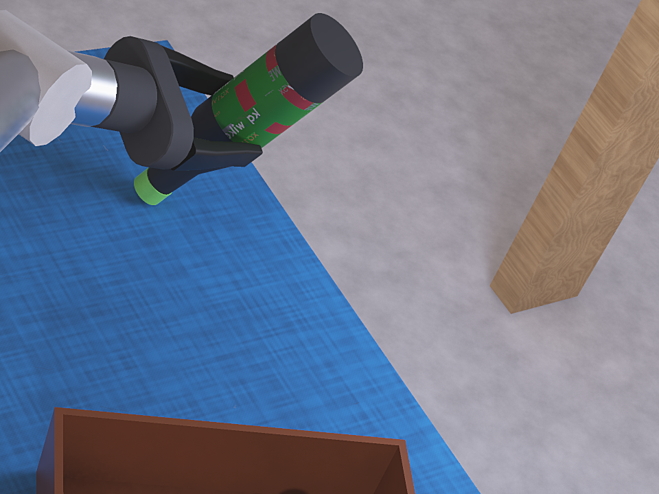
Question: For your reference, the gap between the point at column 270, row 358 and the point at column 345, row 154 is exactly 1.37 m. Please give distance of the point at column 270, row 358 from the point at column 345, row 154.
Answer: 1.37 m

